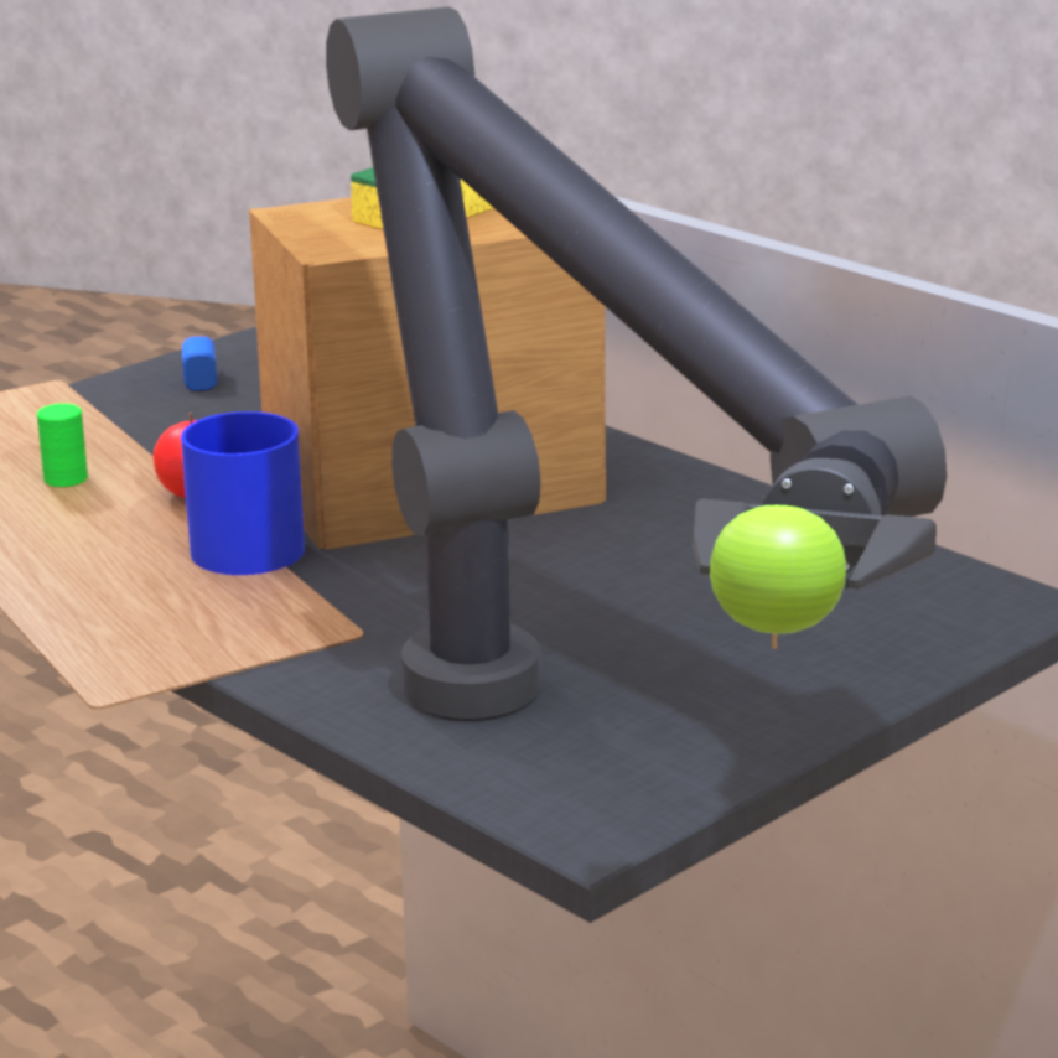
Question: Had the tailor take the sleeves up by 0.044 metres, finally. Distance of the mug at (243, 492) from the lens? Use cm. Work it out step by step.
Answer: Real size ≈ 8.7 cm
Opposite edges: (187, 496), (300, 489)
Apparent size = √((300 - 187)² + (496 - 489)²) = 113 px
Focal length ≈ 2480 px
Depth = focal length · real size / apparent size = 2480 · 8.7 / 113 = 190.9 cm
